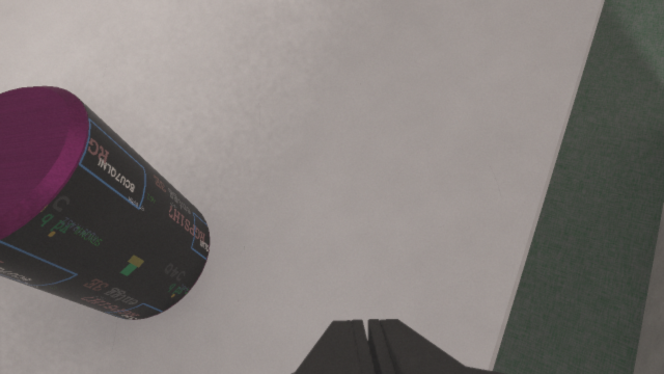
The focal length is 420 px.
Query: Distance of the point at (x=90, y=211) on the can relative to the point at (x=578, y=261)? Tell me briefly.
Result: They're about 1.116 metres apart.
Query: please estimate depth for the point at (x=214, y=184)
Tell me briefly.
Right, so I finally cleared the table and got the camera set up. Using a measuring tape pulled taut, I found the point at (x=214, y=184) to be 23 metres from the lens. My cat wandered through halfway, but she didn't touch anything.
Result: That 23 metres doesn't fit this picture. I'd estimate 0.267 metres.
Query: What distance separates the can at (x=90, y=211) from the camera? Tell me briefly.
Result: It's roughly 0.159 metres from the lens.
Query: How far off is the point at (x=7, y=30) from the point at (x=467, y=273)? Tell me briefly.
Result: About 0.478 metres, straight-line.
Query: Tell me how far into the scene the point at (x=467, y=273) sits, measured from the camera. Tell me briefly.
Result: Approximately 0.207 metres.
